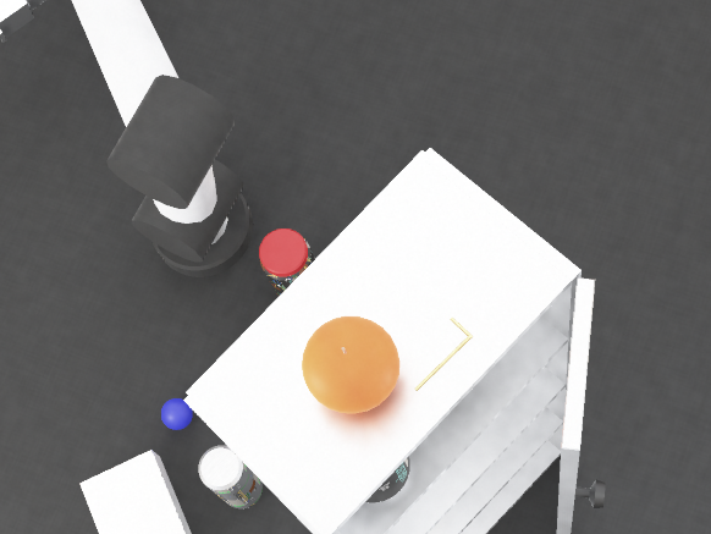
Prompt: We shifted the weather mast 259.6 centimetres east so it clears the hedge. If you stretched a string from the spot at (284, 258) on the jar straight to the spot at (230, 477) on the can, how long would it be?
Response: 27 centimetres

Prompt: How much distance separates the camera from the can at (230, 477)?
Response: 166.1 centimetres

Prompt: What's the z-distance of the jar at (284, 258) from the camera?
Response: 173.6 centimetres

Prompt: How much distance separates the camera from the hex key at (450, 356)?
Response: 113 centimetres

